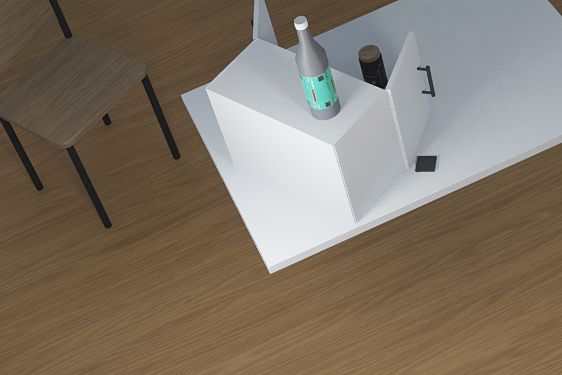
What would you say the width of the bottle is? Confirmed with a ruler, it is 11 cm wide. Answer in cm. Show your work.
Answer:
Real size ≈ 11.0 cm, as given
Answer: 11.0 cm
